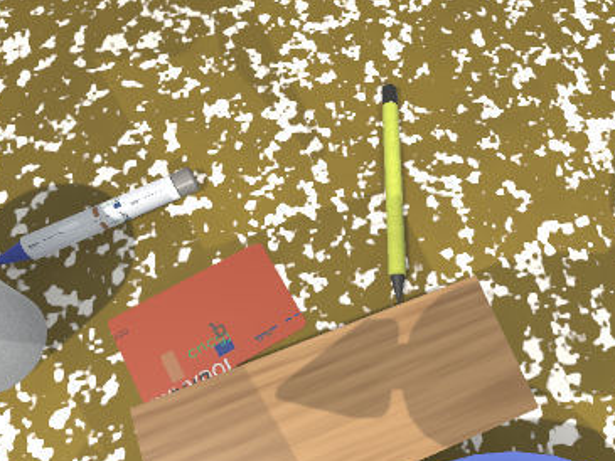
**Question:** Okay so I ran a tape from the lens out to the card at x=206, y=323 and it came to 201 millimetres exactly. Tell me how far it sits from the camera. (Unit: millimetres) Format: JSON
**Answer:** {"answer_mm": 201}

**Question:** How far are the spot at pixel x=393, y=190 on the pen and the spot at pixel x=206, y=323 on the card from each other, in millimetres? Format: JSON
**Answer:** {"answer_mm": 89}

